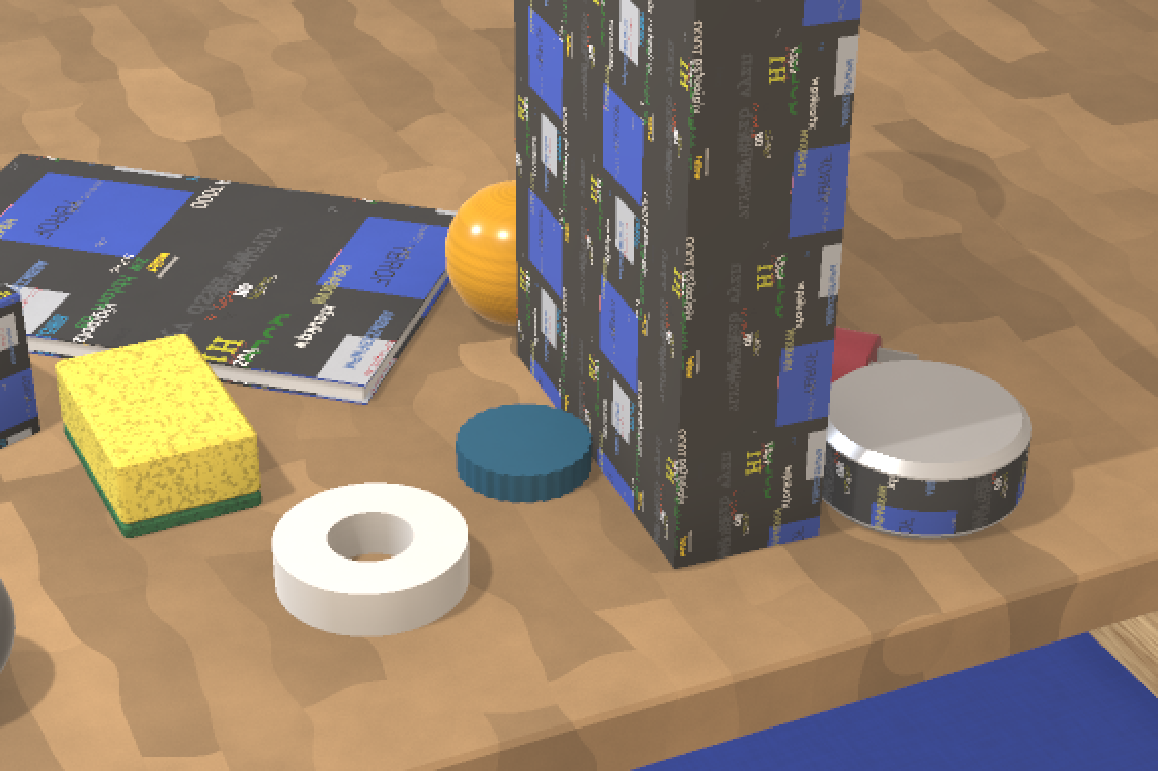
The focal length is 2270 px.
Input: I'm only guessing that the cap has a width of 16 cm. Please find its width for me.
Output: 5.3 cm.
